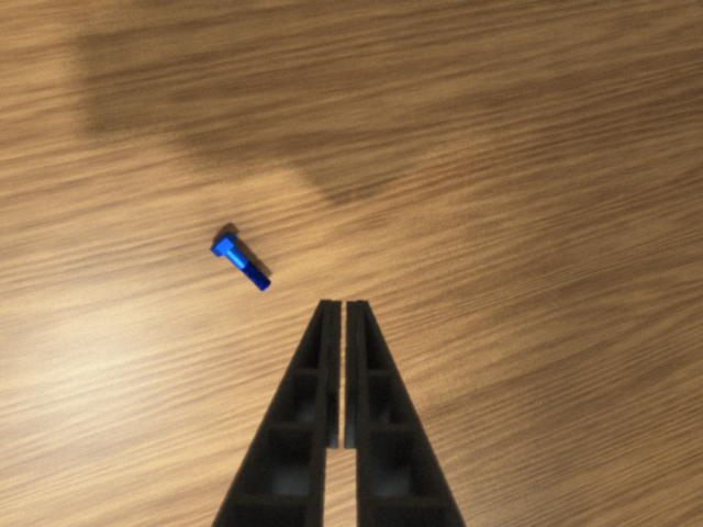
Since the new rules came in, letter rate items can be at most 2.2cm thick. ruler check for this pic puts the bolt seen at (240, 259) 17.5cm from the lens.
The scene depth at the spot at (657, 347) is 24.9cm.
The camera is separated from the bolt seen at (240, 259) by 17.5cm.
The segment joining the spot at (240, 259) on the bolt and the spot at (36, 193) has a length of 6.2cm.
